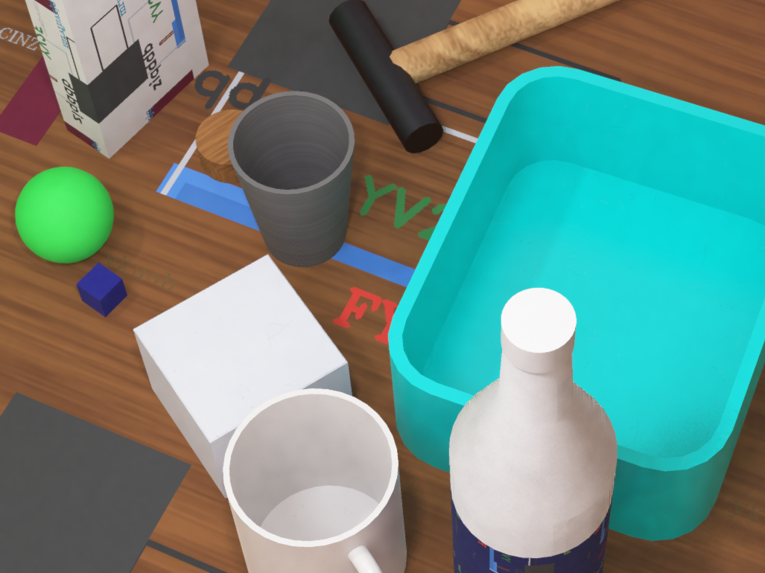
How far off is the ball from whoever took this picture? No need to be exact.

Approx. 108 cm

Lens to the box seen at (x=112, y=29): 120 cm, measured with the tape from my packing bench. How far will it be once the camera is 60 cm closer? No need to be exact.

60 cm

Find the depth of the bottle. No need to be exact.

Approx. 89 cm

